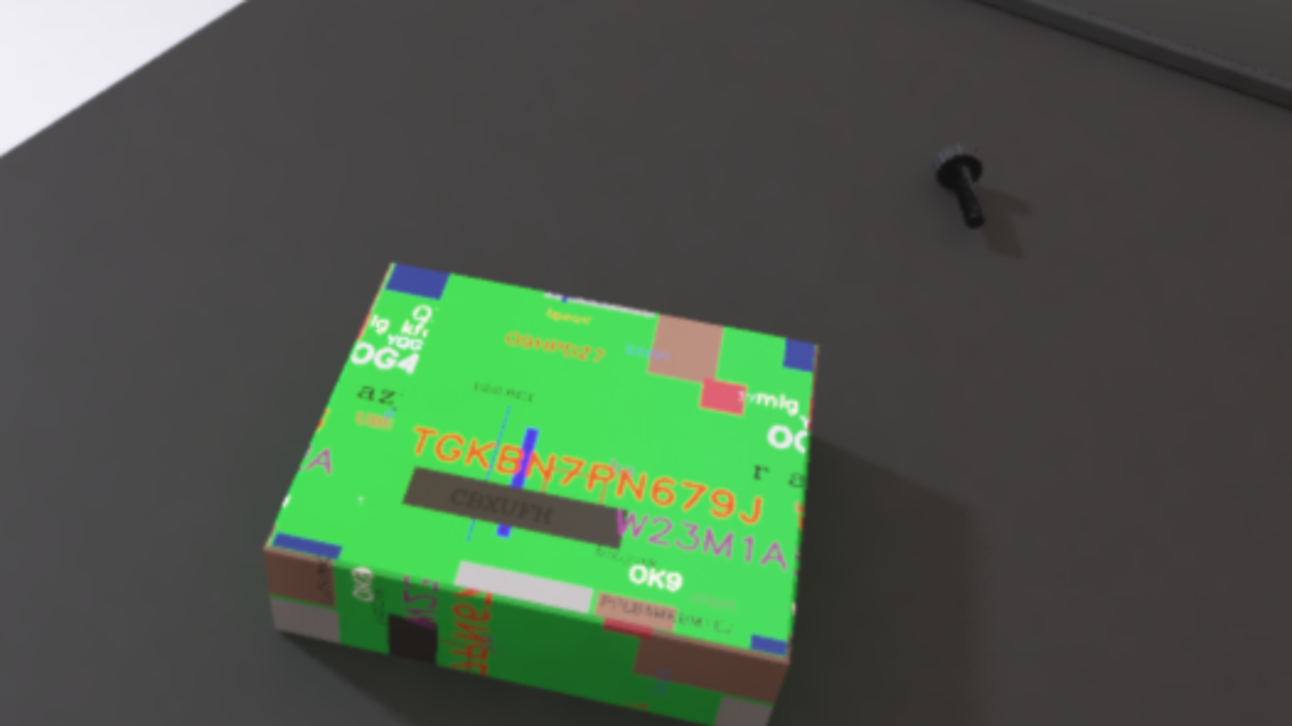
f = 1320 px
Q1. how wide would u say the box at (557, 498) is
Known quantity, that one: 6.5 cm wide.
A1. The answer is 6.5 cm.

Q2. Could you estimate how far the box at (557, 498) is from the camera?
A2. It's 17.1 cm away.

